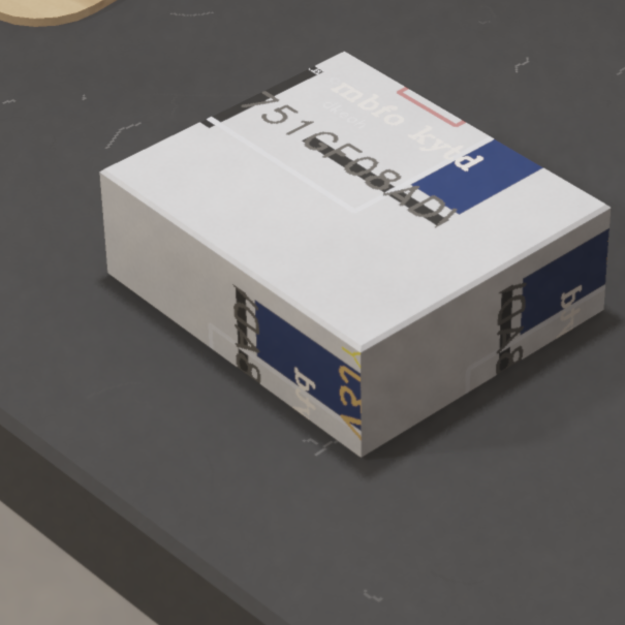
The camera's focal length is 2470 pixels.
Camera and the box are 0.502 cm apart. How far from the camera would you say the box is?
About 0.502 meters, going by the photo. Is 0.502 cm a typo?
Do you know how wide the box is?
roughly 0.088 meters
